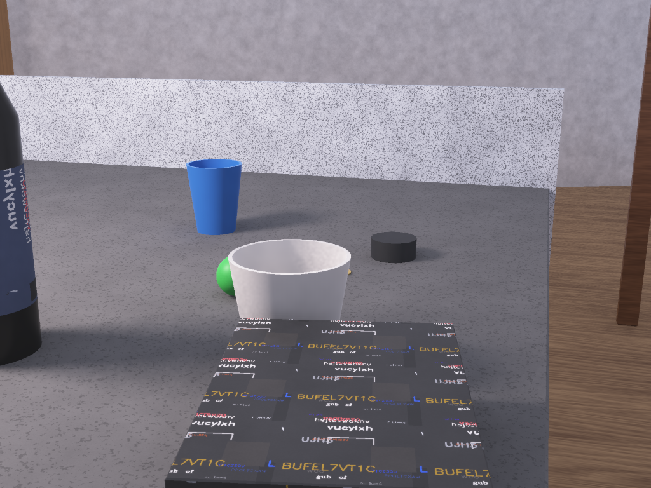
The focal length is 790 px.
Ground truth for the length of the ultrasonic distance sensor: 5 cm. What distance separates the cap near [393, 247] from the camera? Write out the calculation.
True span ≈ 4.9 cm
Edge pixels: (371, 247), (416, 247)
Apparent span = 416 − 371 = 45 px
Depth = focal length × true span ÷ apparent span = 790 × 4.9 ÷ 45 = 86.0 cm
